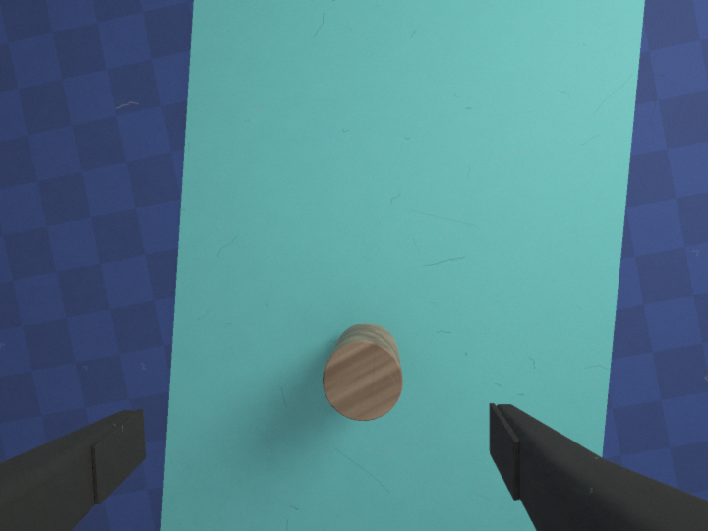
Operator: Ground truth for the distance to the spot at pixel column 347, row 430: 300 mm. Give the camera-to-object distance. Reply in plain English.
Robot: 300 mm.
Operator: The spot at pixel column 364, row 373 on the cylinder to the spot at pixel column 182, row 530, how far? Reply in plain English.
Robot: I get 164 mm.
